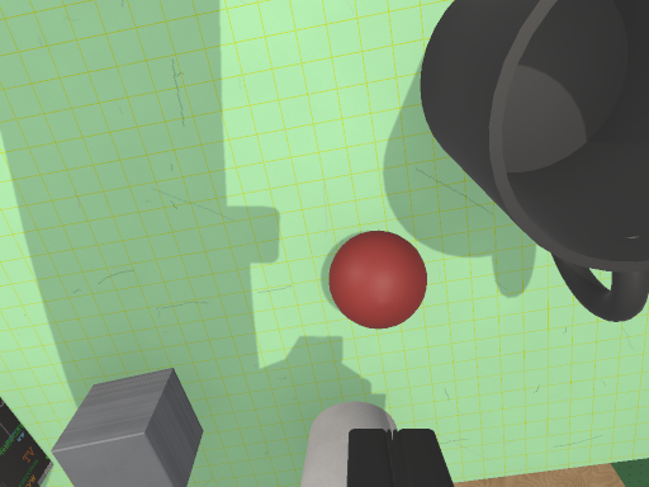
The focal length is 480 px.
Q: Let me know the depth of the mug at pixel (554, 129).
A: about 0.195 m
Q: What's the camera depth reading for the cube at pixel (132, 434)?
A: about 0.208 m
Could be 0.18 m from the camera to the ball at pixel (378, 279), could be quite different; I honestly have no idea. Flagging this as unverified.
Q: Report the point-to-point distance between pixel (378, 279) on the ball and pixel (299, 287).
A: about 0.056 m
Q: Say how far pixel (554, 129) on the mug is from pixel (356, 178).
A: about 0.082 m
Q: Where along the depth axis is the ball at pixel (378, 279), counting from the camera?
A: about 0.183 m
